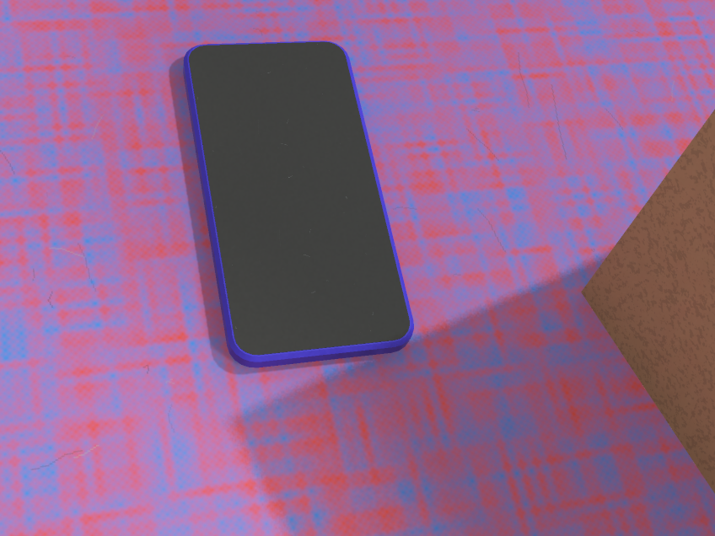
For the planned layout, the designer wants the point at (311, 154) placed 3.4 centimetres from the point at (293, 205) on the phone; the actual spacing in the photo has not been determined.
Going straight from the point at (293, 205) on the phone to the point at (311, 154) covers 2.5 centimetres.
